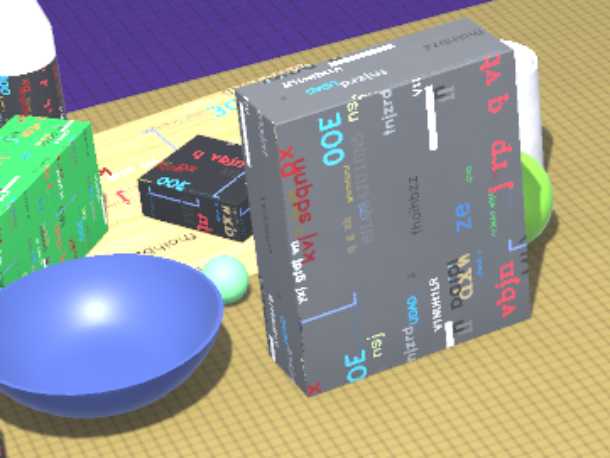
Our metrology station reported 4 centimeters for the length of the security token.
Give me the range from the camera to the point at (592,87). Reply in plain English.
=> The z-distance from the camera to the point at (592,87) is 189 centimeters.
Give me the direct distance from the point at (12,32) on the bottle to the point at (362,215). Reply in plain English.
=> The distance from the point at (12,32) on the bottle to the point at (362,215) is 38 centimeters.
